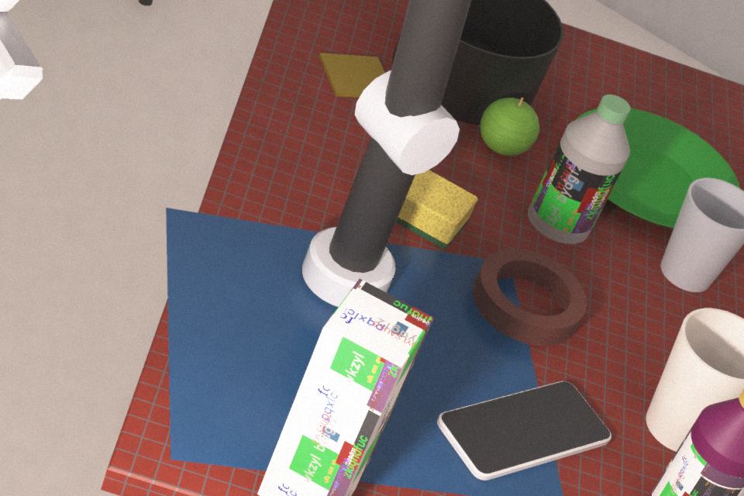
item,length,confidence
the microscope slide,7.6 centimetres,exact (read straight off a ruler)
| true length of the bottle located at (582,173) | 16 centimetres. |
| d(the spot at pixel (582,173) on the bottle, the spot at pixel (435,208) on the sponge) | 15 centimetres. |
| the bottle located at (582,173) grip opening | 7 centimetres. |
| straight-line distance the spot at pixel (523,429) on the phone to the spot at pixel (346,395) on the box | 28 centimetres. |
